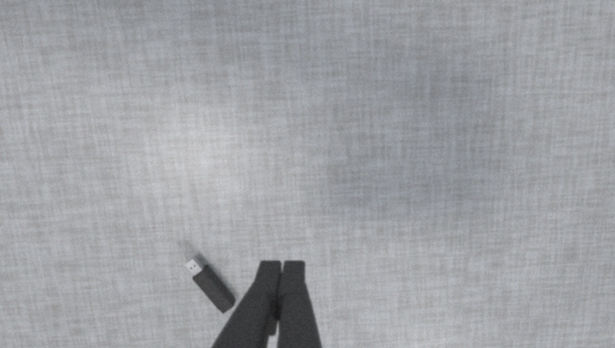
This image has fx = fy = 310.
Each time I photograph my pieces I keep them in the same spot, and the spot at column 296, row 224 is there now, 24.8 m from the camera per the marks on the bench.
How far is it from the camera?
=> 24.8 m can't be right. It looks like about 24.8 centimetres.
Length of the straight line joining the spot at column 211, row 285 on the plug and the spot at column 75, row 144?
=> Roughly 14.8 centimetres.
